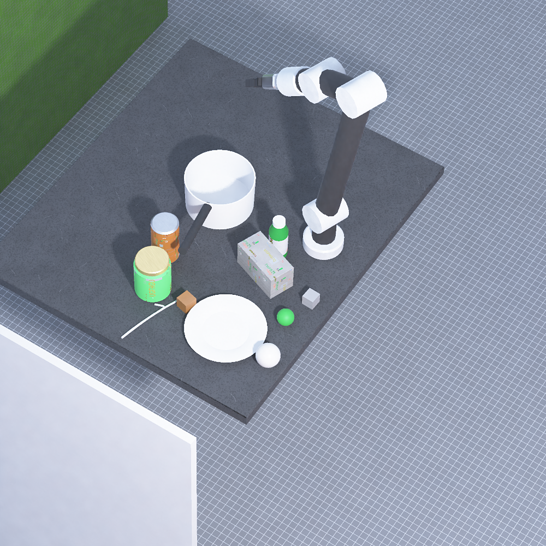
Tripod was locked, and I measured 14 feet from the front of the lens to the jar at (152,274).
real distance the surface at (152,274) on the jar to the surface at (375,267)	4 feet
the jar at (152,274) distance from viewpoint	14 feet
